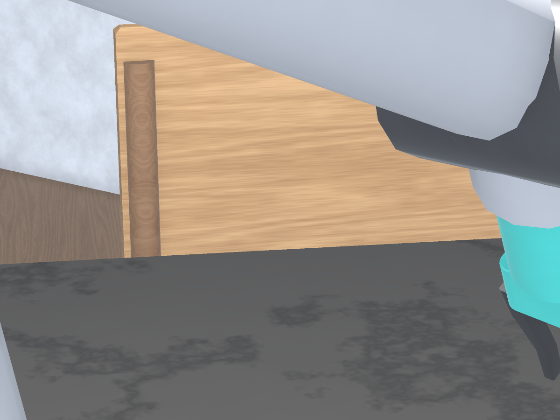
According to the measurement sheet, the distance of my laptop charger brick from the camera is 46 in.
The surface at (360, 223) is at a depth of 75 in.
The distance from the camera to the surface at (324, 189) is 74 in.
